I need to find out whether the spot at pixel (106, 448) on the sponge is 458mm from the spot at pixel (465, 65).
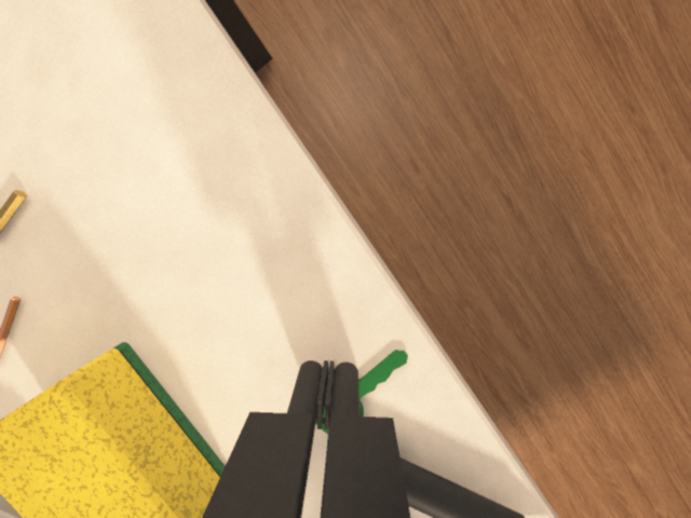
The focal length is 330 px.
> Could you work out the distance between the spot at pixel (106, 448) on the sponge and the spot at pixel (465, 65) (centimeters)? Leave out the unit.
112
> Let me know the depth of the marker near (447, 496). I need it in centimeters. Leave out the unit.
15.1
